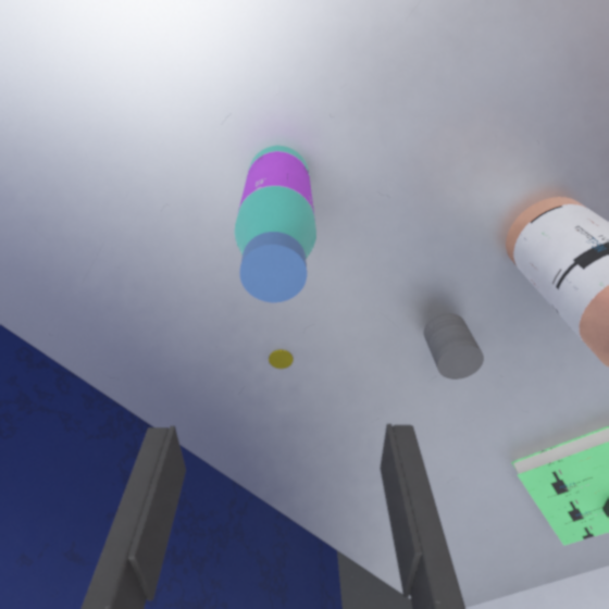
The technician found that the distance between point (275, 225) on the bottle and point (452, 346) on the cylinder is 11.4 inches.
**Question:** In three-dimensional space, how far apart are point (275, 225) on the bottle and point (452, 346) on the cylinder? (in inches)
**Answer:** 11.4 inches

